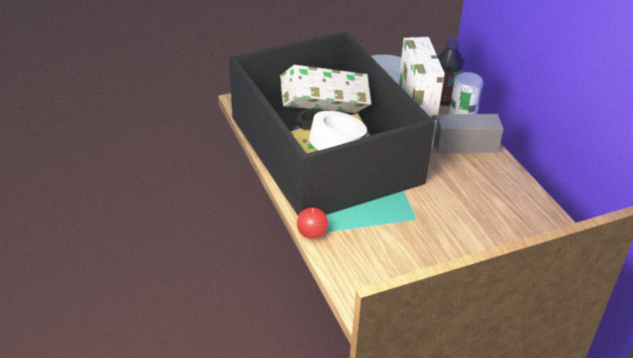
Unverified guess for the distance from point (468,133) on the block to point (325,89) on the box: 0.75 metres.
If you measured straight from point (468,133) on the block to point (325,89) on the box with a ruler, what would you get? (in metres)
0.35 metres
